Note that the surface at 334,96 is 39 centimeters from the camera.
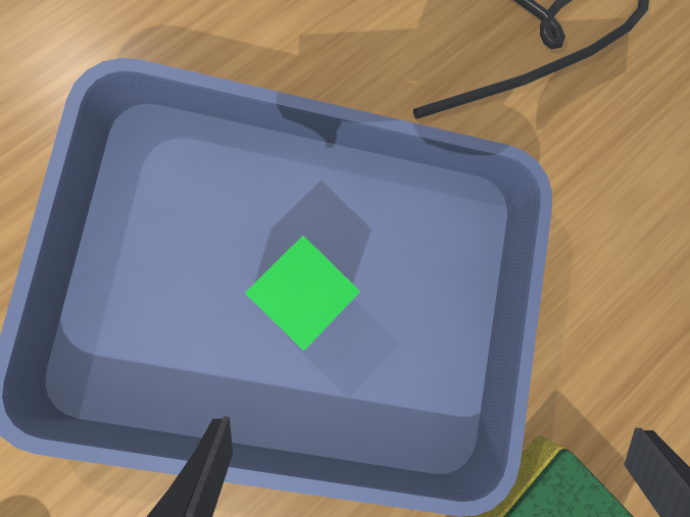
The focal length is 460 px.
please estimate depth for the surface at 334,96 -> 39 centimeters
